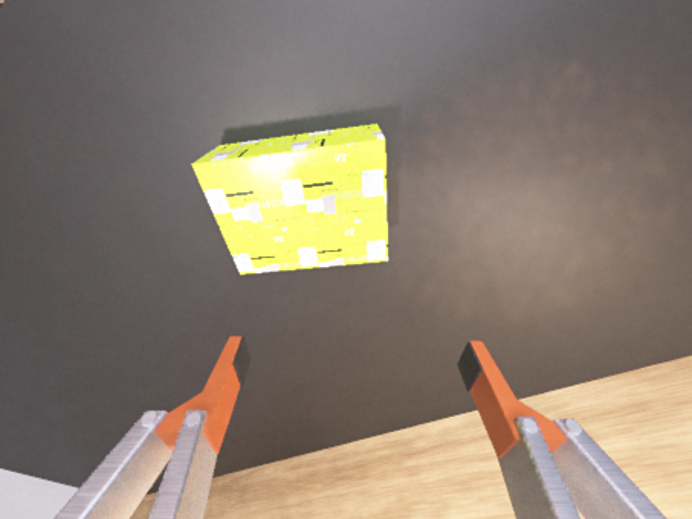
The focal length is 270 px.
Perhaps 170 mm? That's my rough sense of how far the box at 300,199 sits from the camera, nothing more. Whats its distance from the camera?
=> 201 mm
